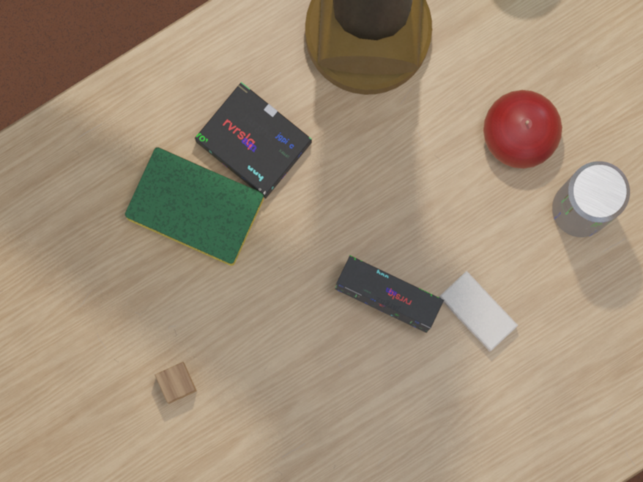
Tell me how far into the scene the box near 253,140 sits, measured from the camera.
2.06m
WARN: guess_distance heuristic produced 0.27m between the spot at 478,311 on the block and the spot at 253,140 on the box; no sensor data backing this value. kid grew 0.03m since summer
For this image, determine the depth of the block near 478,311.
2.06m
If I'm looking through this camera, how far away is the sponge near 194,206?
2.05m
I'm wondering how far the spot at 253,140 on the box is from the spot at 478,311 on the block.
0.26m
